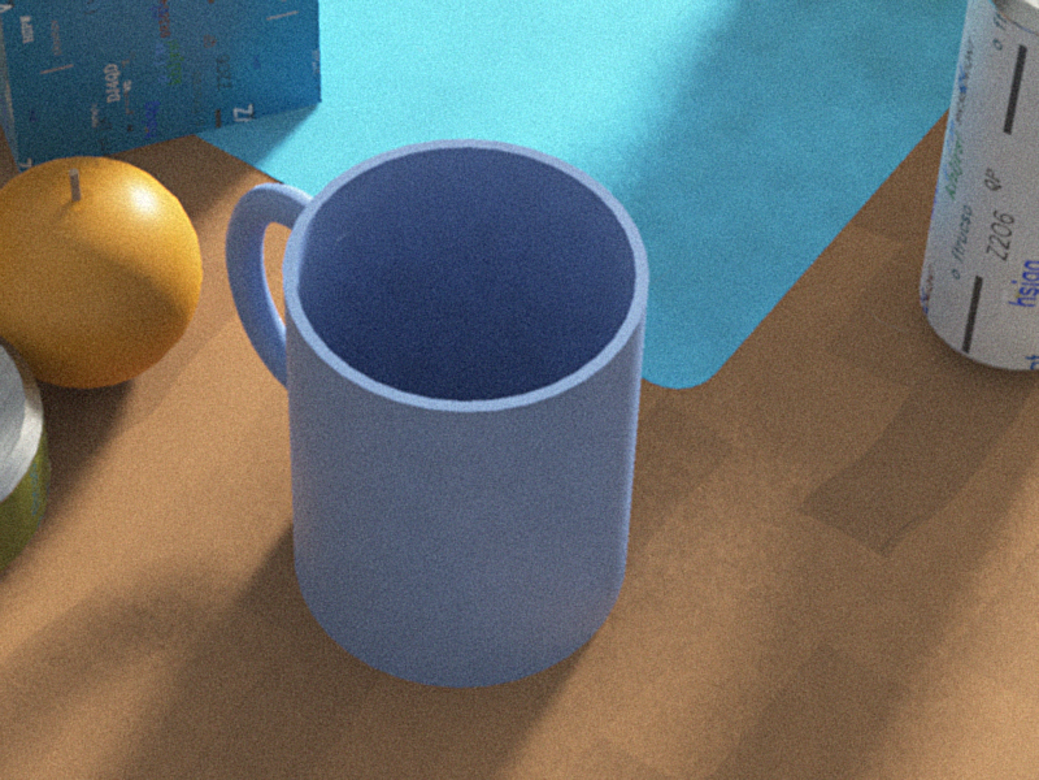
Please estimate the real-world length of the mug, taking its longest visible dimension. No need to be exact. 14 cm
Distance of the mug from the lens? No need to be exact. 82 cm
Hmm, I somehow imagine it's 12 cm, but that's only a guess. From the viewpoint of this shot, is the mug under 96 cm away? yes
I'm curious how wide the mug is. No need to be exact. 9 cm
